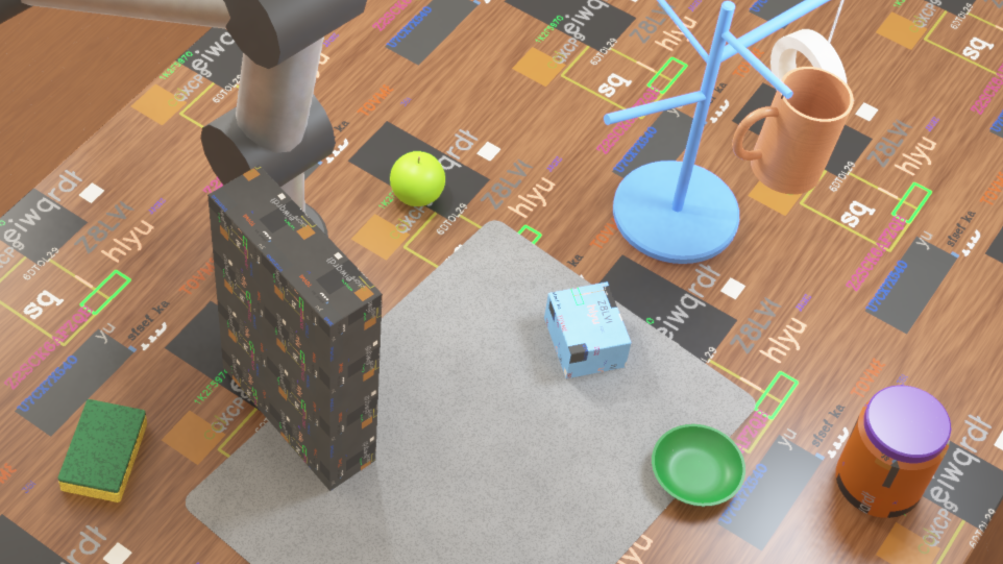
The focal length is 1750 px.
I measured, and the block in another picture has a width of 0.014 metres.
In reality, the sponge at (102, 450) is 0.07 metres wide.
